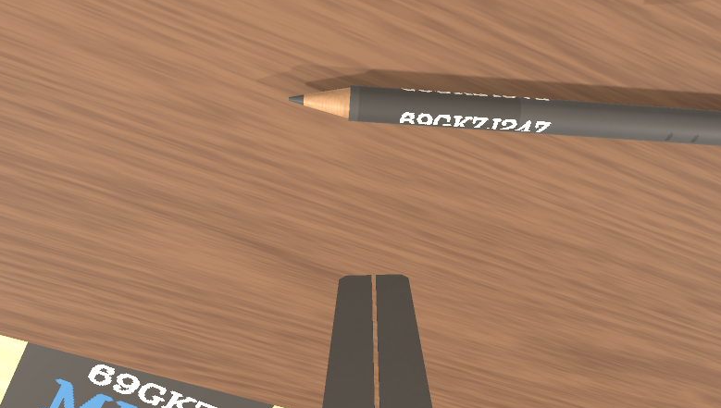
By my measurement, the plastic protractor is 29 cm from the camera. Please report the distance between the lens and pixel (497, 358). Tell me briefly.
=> Somewhere near 20.6 cm.
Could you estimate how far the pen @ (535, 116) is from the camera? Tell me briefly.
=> 14.6 cm, roughly.
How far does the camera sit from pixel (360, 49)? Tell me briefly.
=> Looks like 14.6 cm.
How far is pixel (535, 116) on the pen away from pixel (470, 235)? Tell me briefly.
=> My estimate is 4.6 cm.
